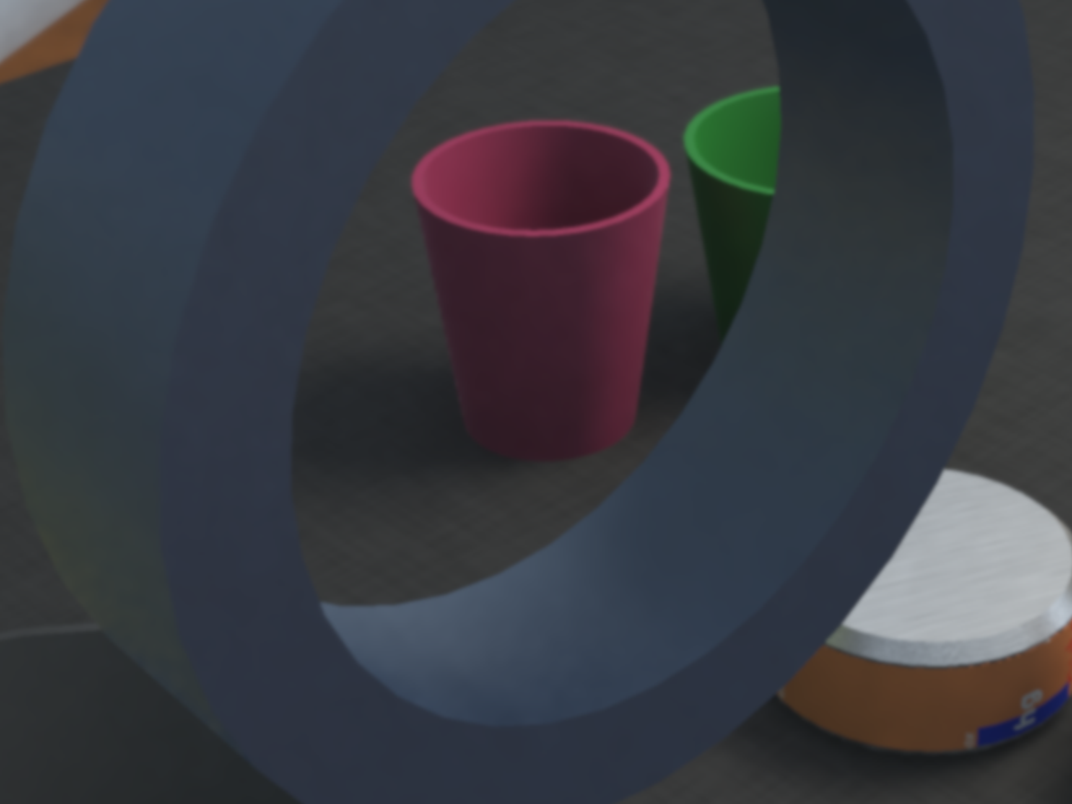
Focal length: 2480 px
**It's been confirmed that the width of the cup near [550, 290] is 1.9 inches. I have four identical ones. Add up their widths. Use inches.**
7.6 inches

